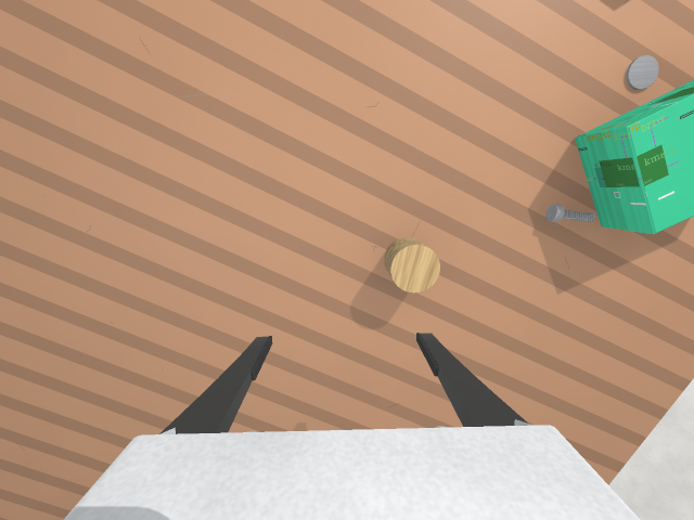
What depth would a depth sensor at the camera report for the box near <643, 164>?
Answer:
It's 16.6 centimetres away.
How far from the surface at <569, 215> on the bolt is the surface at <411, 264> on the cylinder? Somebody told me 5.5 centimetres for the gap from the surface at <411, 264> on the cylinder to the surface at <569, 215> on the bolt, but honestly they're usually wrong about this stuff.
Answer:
Approximately 11.1 centimetres.
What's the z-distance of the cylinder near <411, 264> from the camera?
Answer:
That's 18.6 centimetres.
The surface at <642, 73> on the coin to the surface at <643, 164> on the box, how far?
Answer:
Approximately 7 centimetres.
